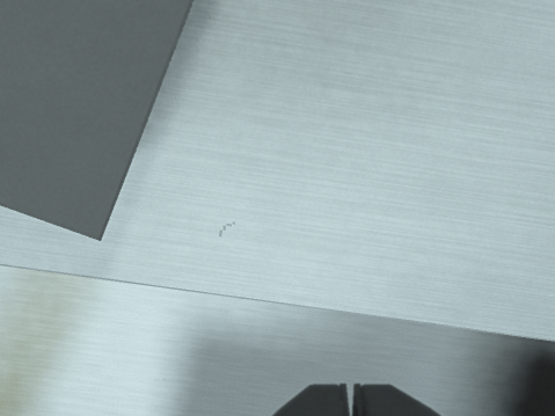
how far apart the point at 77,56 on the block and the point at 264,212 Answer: Straight line: 75 mm.
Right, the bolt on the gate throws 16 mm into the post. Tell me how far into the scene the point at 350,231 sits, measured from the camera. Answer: 208 mm or so.
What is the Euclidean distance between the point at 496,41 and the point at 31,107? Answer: 105 mm or so.
